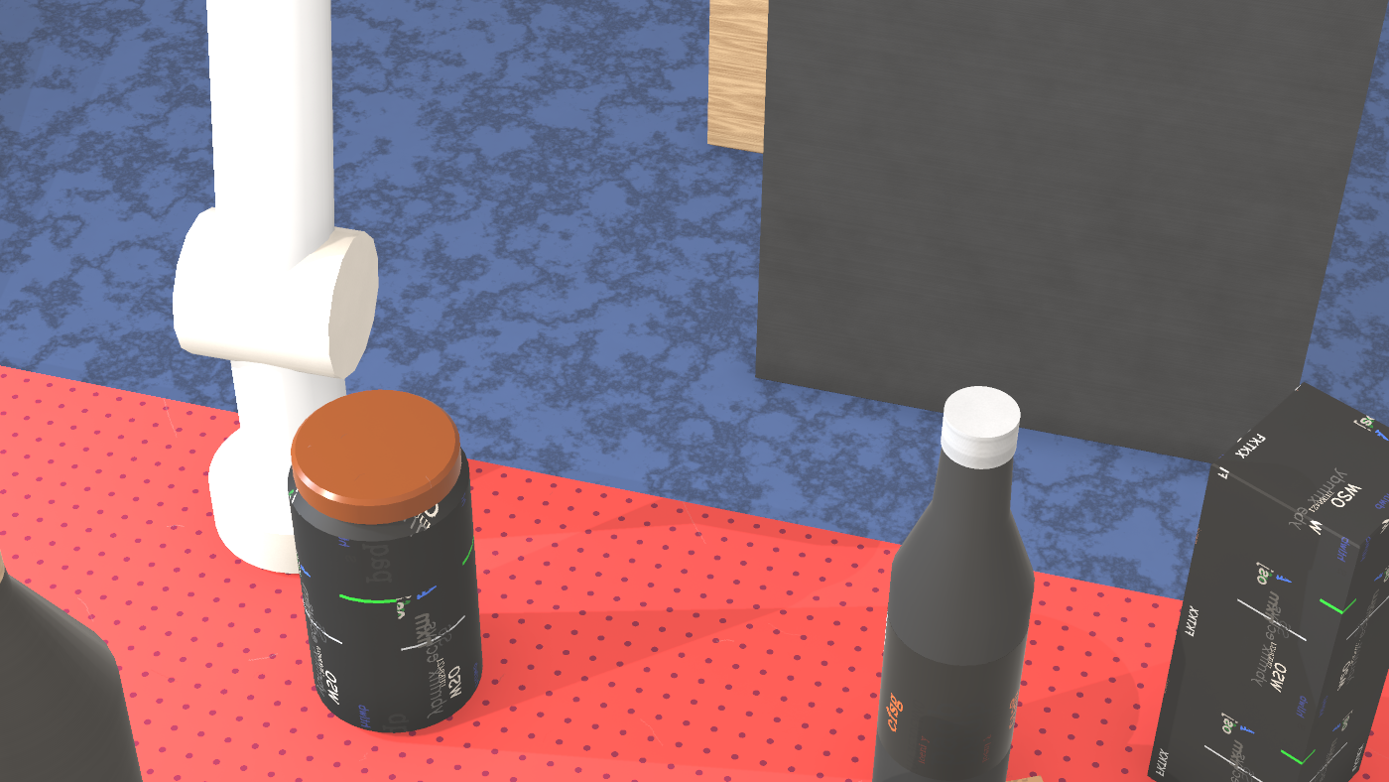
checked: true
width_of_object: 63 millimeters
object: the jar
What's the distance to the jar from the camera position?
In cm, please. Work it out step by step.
Real size = 6.3 cm (as stated)
Edge pixels: (299, 567), (474, 555)
Apparent size = sqrt((474 - 299)**2 + (567 - 555)**2) = 175 px
Focal length ~ 2510 px
Distance = focal length * real size / apparent size = 2510 * 6.3 / 175 = 90.4 cm
